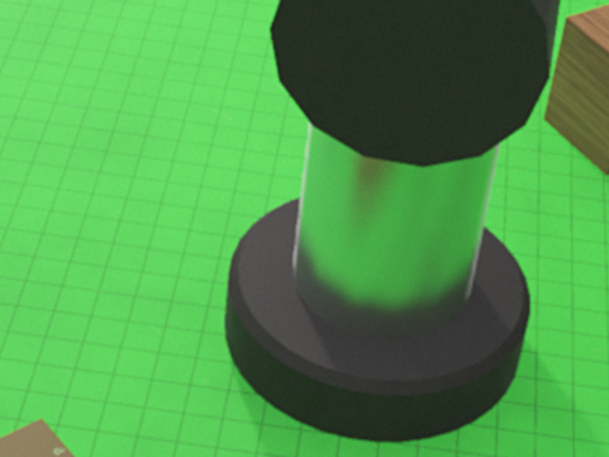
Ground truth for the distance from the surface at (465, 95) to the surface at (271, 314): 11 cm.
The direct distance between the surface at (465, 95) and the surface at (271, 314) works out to 11 cm.
